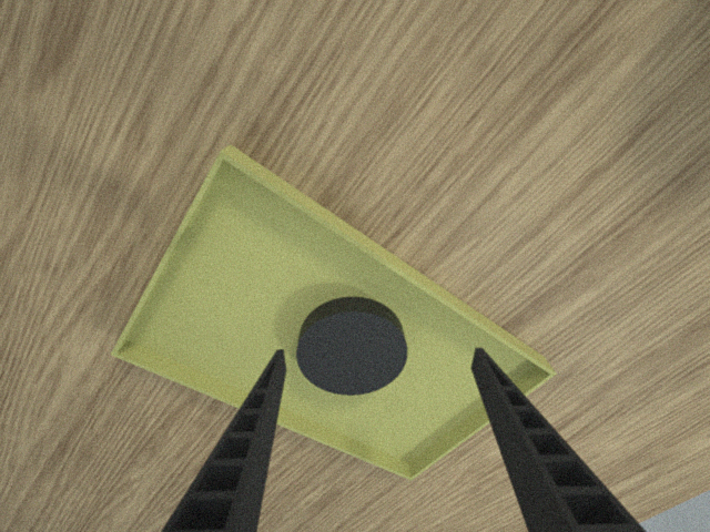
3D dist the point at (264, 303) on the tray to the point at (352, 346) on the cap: 0.05 m.
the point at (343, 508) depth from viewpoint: 0.276 m.
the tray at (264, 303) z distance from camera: 0.174 m.
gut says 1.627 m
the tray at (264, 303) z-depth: 0.174 m.
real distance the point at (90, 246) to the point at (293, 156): 0.105 m.
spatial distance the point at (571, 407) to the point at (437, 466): 0.102 m.
